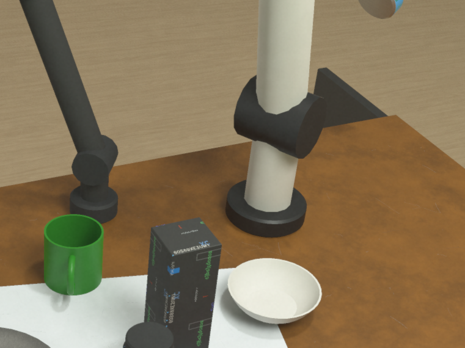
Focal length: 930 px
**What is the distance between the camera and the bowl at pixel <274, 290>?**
~1429 millimeters

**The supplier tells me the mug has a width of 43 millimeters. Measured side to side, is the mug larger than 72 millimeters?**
no

